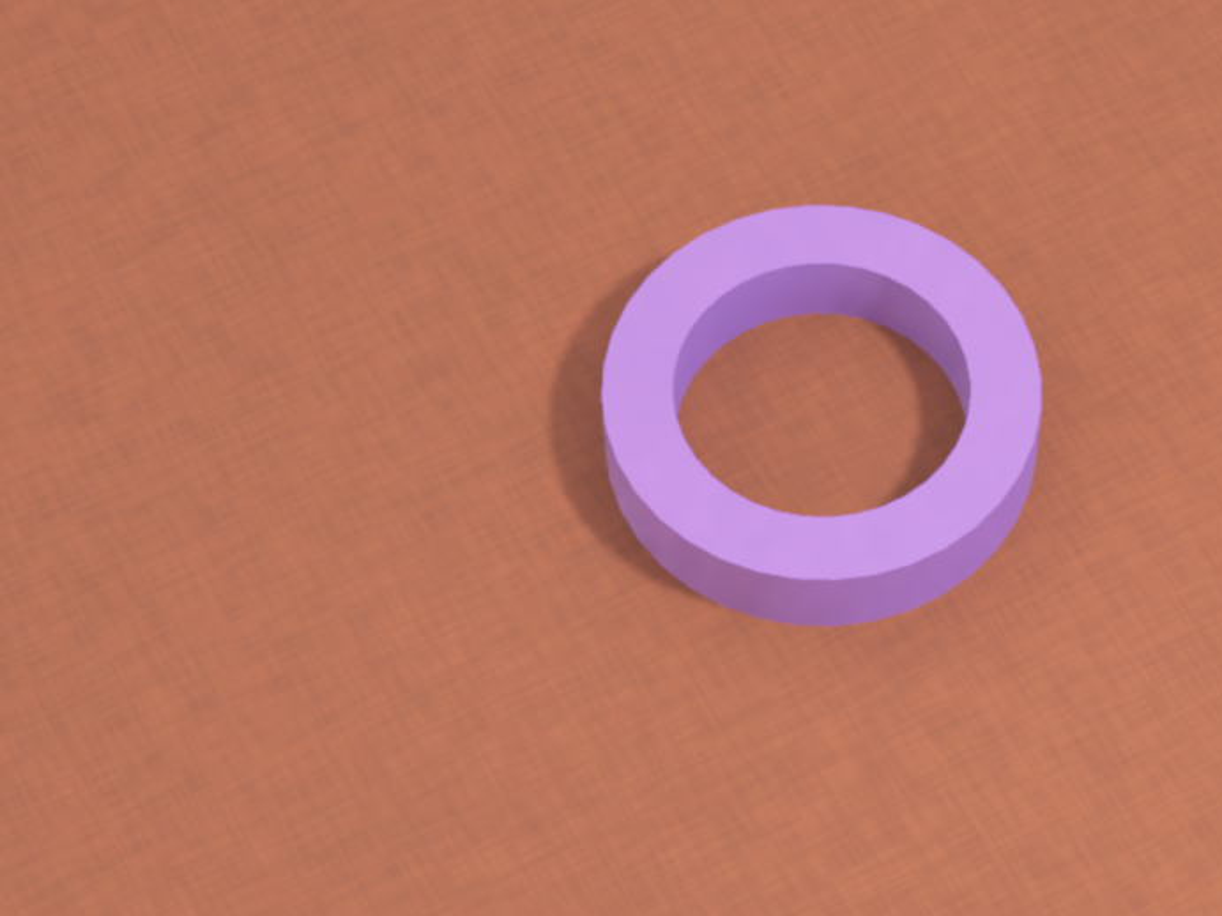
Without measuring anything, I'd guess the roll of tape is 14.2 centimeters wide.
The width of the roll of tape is 11 centimeters.
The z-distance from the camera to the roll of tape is 112.8 centimeters.
